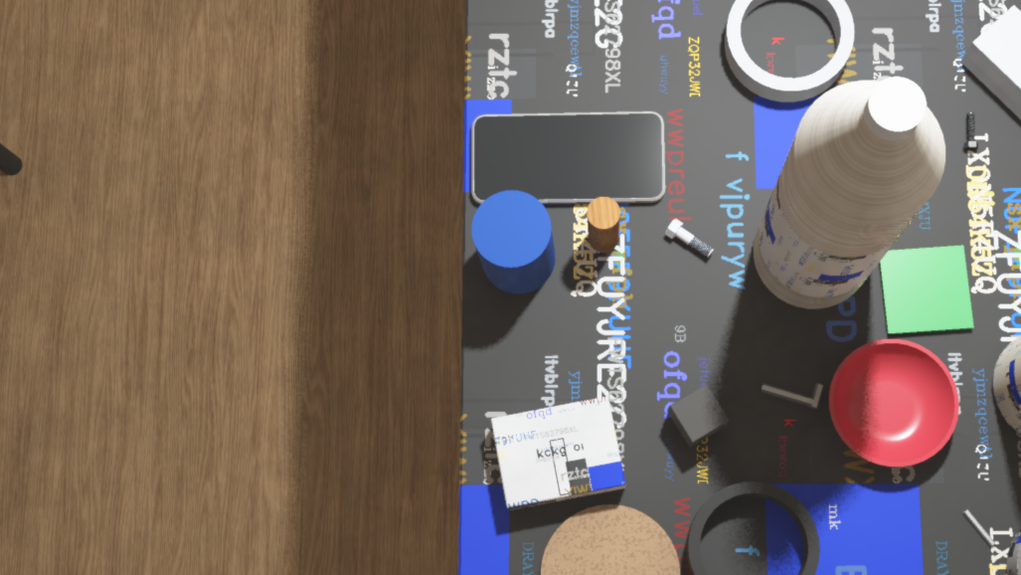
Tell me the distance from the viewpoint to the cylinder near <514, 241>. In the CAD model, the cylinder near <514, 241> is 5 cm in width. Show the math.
Physical span = 5.0 cm (given)
Endpoints: (476, 247), (551, 236)
Span in pixels = √((551 - 476)² + (247 - 236)²) = 76 px
Focal length ≈ 1390 px
Depth = focal length × physical span / span in pixels = 1390 × 5.0 / 76 = 91.4 cm
